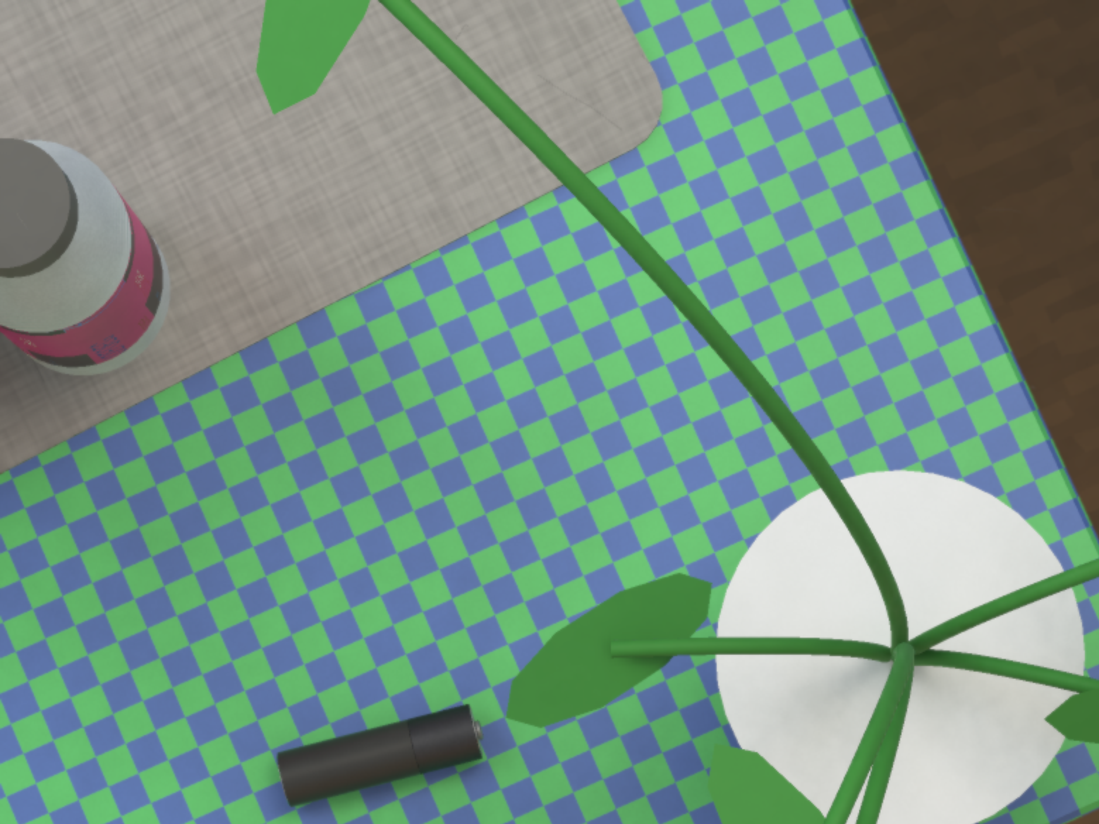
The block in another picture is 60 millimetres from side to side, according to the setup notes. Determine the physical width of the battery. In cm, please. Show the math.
Distance ≈ 99.8 cm
Edge pixels: (374, 728), (388, 782)
Size in pixels = √((388 − 374)² + (782 − 728)²) = 56 px
Focal length ≈ 3990 px
Actual size = distance × size in pixels / focal length = 99.8 × 56 / 3990 = 1.4 cm
